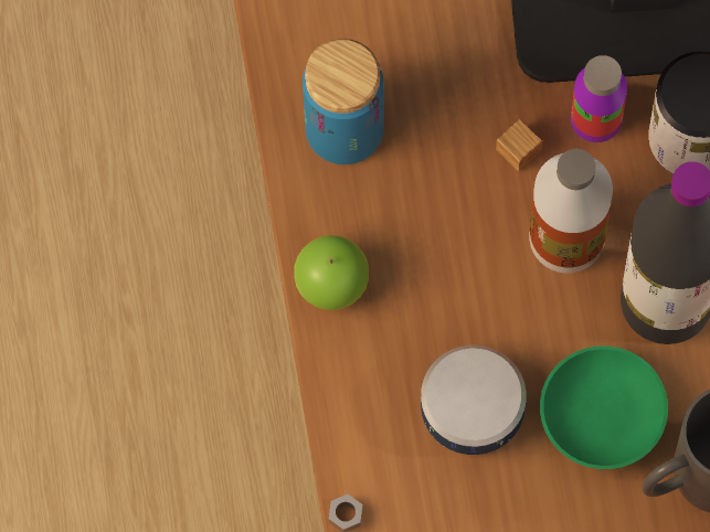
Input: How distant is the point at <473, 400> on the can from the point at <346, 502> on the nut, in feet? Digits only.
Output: 0.4
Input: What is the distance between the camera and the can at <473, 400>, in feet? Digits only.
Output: 10.7
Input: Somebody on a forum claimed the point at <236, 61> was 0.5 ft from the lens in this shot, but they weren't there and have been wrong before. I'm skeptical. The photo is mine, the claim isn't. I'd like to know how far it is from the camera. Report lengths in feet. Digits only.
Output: 13.5
